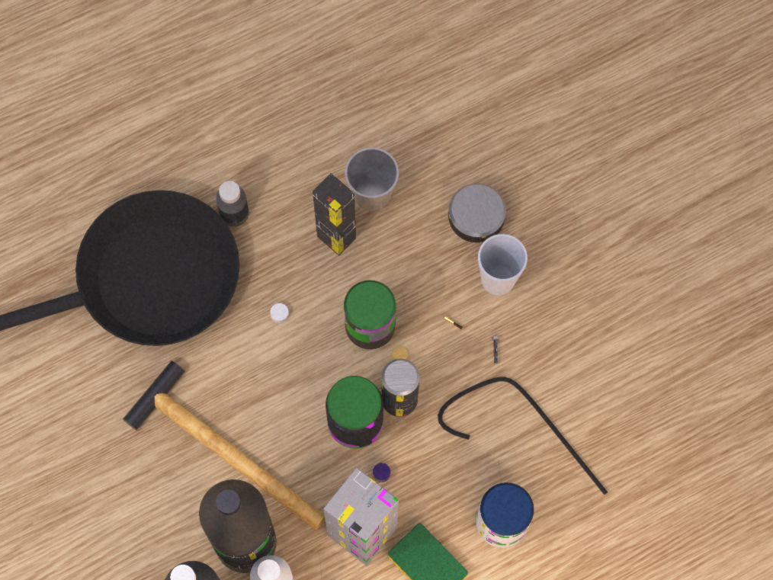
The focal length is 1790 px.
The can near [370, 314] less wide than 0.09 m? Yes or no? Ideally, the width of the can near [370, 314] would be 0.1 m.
yes
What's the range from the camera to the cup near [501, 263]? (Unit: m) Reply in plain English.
2.65 m.
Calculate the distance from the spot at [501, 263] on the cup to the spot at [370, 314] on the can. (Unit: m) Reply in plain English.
approx 0.24 m
